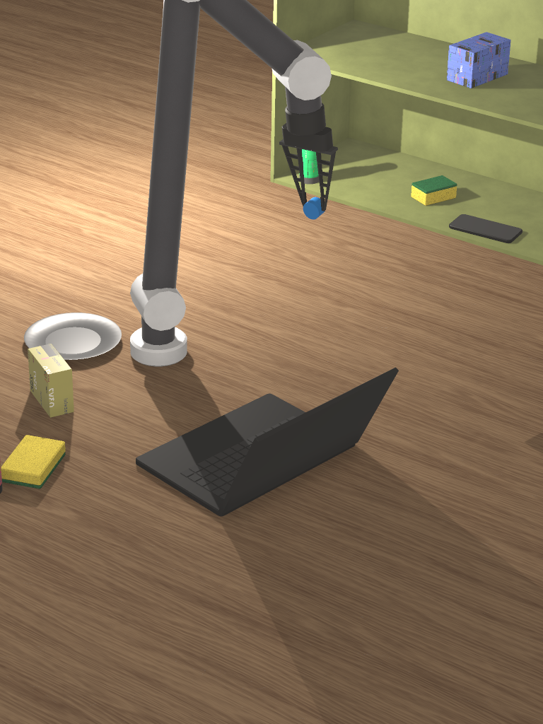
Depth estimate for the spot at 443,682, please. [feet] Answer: 8
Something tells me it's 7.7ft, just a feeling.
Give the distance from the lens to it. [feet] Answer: 8
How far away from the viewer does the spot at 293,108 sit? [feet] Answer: 10
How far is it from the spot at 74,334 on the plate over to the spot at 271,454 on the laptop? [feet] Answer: 2.3
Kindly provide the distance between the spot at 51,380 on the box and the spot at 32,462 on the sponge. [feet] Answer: 0.6
